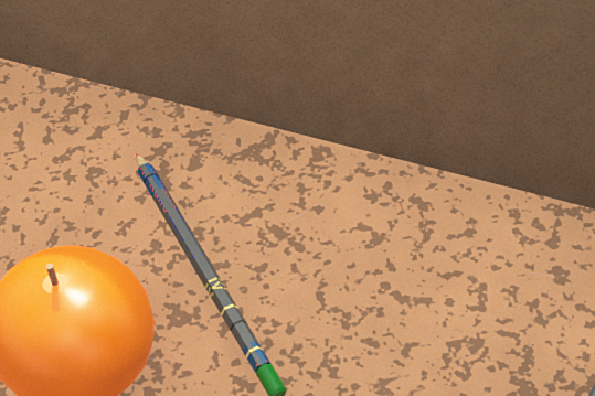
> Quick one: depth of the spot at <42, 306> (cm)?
Its depth is about 51.8 cm.
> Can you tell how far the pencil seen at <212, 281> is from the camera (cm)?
The depth is 58.2 cm.
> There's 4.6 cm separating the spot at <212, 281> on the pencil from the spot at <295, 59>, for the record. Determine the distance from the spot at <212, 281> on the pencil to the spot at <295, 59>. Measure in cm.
Straight line: 4.6 cm.
